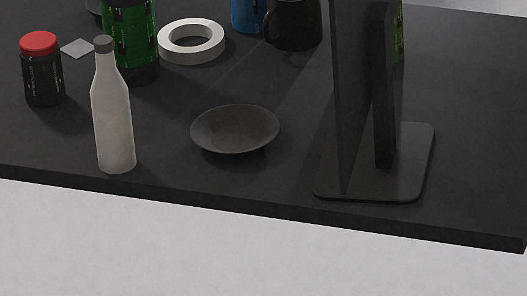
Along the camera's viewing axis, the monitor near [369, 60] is 3.73 m out.
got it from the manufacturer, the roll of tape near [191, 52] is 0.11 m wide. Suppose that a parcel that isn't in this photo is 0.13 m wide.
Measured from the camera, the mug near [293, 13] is 4.01 m away.
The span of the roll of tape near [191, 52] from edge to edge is 0.11 m.
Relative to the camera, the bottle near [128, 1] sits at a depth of 3.9 m.
